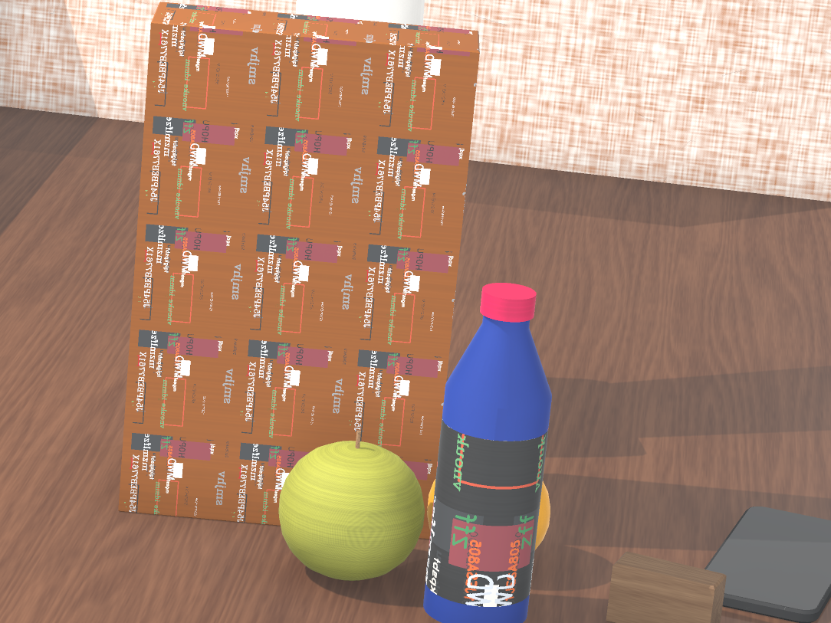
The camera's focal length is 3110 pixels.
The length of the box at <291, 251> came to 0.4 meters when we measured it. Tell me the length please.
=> 0.4 meters
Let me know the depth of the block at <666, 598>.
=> approximately 2.3 meters
